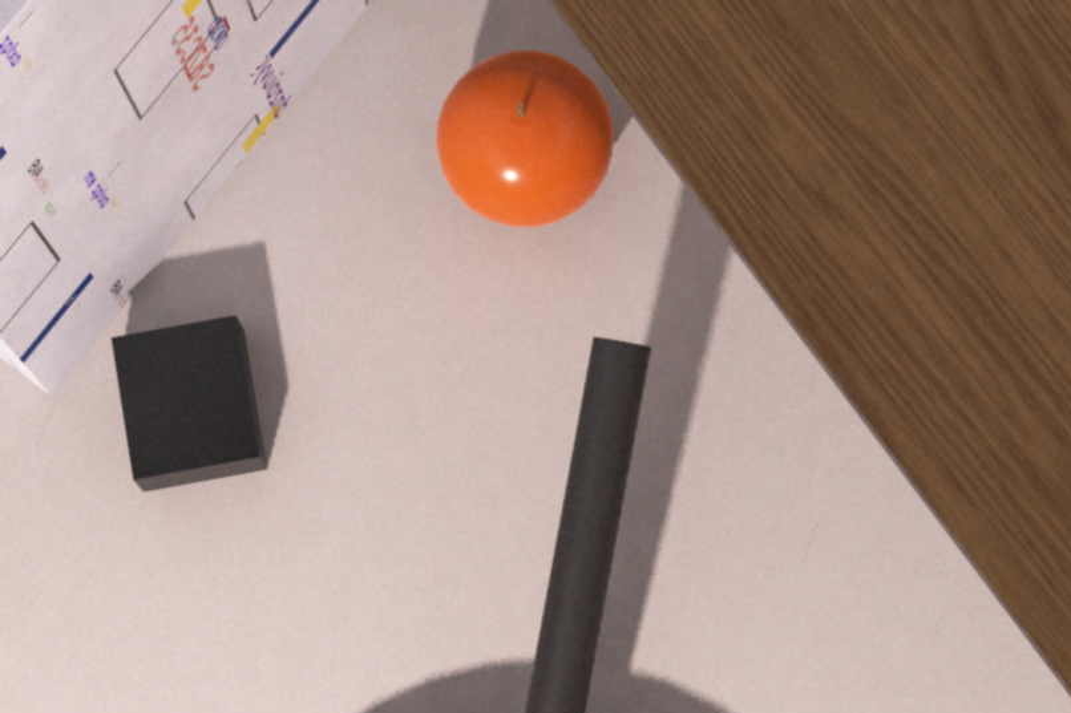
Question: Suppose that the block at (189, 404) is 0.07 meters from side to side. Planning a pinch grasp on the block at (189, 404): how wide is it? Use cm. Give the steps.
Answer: Real size ≈ 7.0 cm (from the question)
So the width is 7.0 cm.
